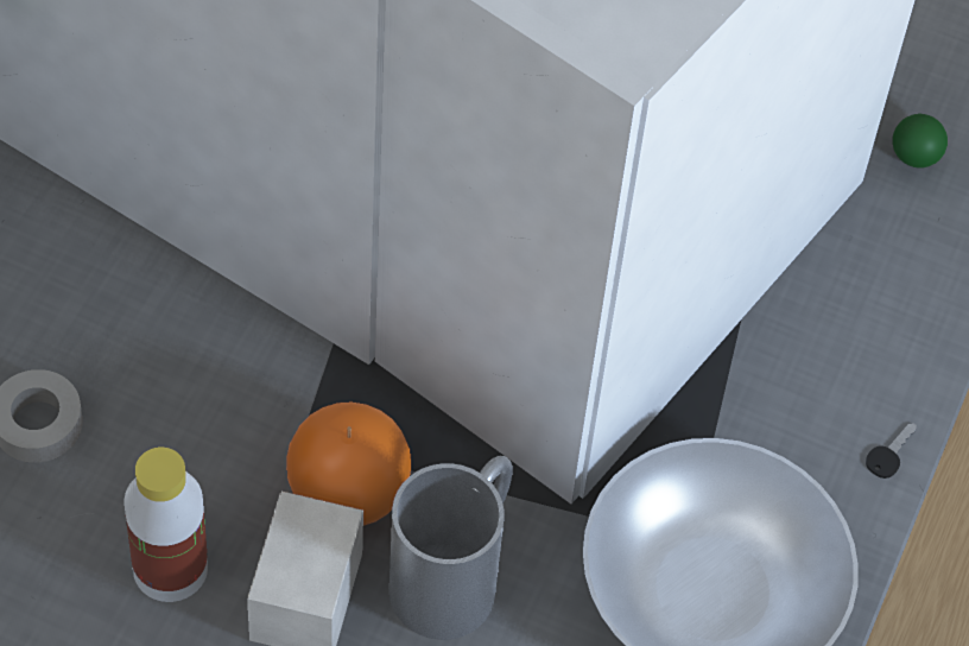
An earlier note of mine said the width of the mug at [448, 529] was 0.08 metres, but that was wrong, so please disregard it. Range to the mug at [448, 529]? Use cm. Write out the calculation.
Physical size ≈ 6.6 cm
Edge pixels: (390, 536), (499, 552)
Apparent size = √((499 - 390)² + (552 - 536)²) = 110 px
Focal length ≈ 2620 px
Depth = focal length · physical size / apparent size = 2620 · 6.6 / 110 = 157.2 cm
